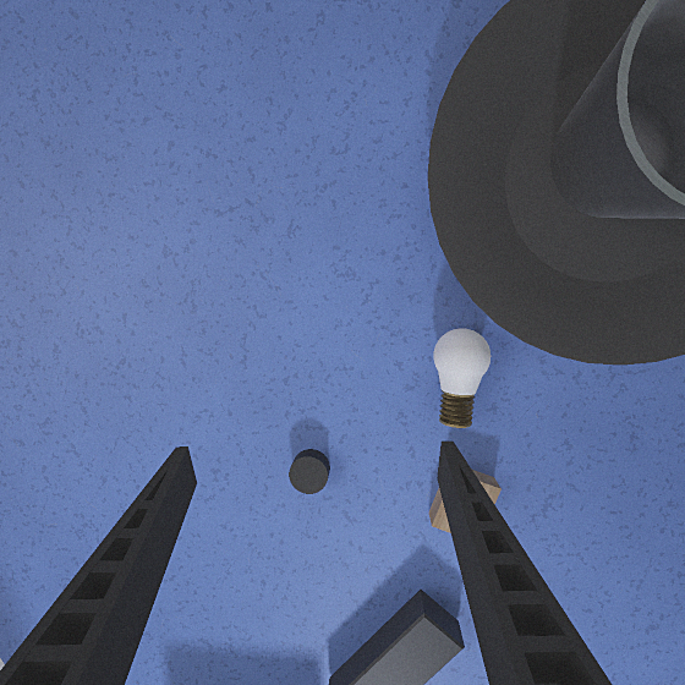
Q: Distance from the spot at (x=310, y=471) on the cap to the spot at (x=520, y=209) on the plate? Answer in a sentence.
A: The 3D distance between the spot at (x=520, y=209) on the plate and the spot at (x=310, y=471) on the cap comes to 17.3 cm.
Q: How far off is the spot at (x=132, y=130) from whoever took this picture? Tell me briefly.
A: The camera depth at the spot at (x=132, y=130) is 22.8 cm.
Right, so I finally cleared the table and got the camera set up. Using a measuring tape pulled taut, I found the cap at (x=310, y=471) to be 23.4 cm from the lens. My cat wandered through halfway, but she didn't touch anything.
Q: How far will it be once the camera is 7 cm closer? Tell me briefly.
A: It works out to 16.4 cm.
